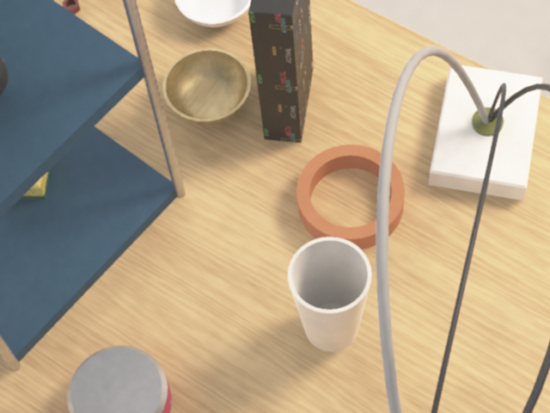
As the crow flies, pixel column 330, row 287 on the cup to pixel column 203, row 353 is 0.127 m.
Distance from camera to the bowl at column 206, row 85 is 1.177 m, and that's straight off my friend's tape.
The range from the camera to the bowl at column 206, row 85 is 1.177 m.
